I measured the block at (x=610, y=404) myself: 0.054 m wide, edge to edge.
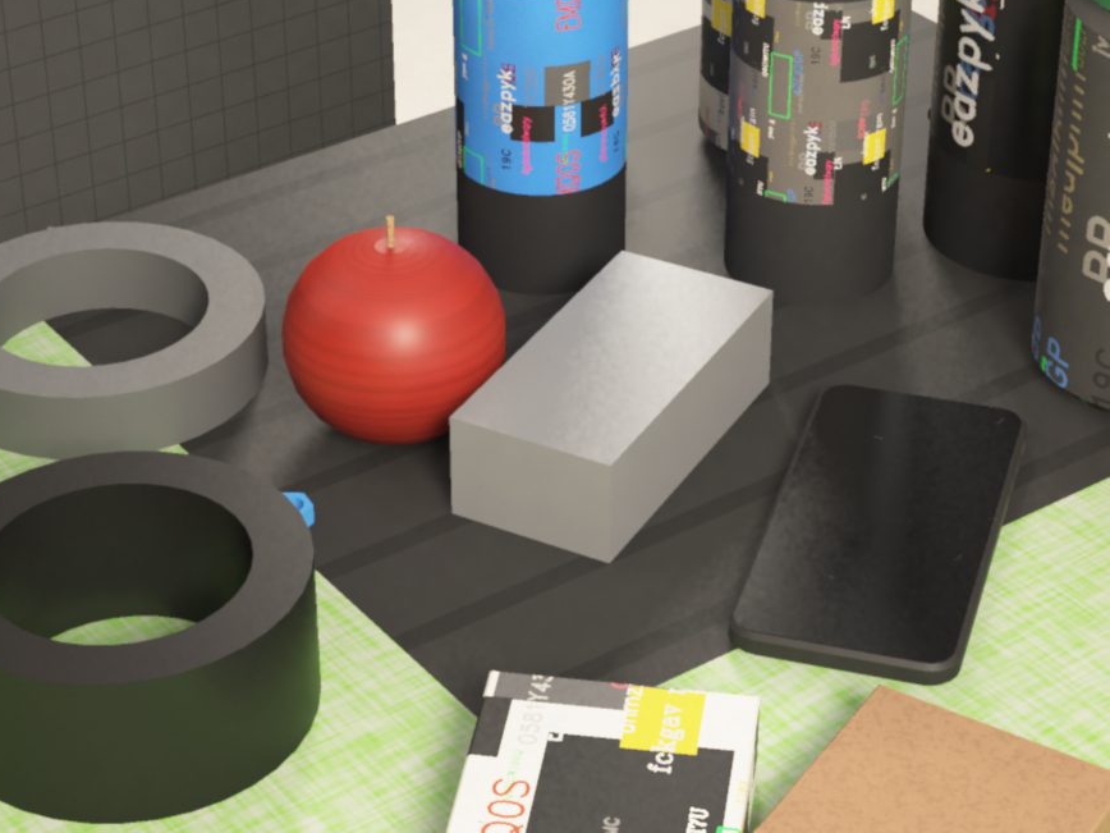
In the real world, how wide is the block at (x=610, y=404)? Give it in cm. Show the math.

Real size ≈ 5.4 cm (as stated)
No estimate is needed, so the answer is 5.4 cm.
